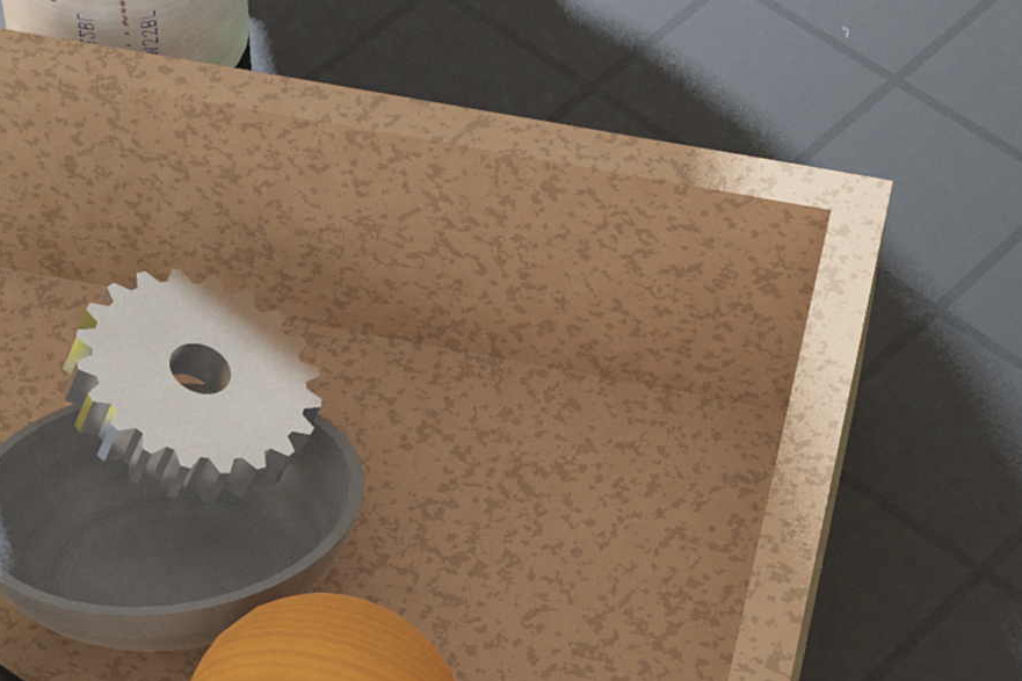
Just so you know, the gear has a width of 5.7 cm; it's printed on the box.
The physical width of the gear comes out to 5.7 cm.
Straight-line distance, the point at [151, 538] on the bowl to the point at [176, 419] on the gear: 4 cm.
